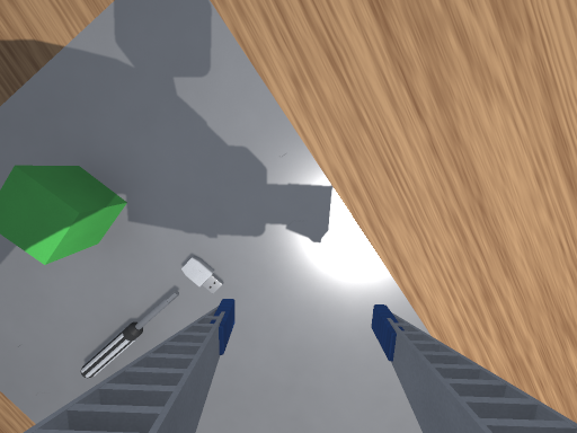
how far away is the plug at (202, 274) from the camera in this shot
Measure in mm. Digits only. 195
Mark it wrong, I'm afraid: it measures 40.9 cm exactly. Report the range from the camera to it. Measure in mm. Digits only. 409
